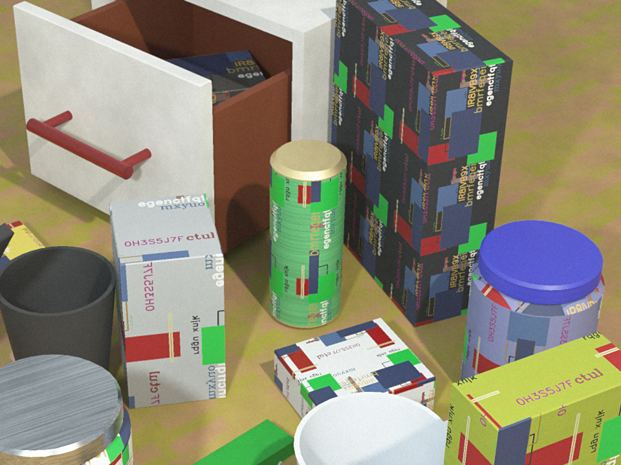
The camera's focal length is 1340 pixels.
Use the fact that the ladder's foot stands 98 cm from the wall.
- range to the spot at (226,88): 110.4 cm
